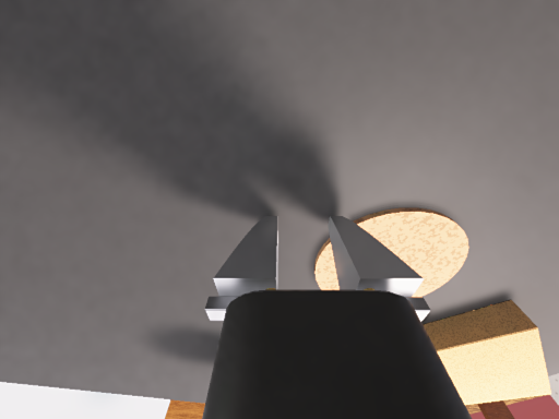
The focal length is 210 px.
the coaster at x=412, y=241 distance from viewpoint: 132 mm.
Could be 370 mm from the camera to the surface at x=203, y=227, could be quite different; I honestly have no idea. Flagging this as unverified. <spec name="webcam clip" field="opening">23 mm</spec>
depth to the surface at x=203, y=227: 134 mm.
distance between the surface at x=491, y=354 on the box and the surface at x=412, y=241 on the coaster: 159 mm.
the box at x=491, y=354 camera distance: 184 mm.
